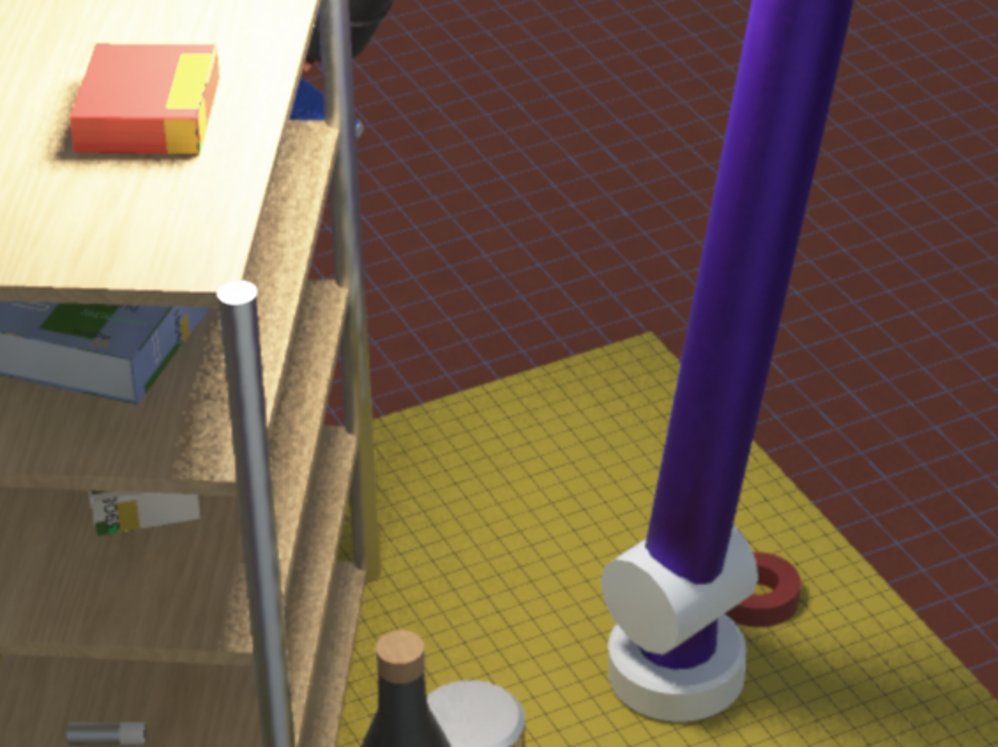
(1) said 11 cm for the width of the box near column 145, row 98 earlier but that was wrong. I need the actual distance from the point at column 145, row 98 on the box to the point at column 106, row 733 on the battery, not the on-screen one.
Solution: 43 cm.
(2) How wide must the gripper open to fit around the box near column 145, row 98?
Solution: 8 cm.
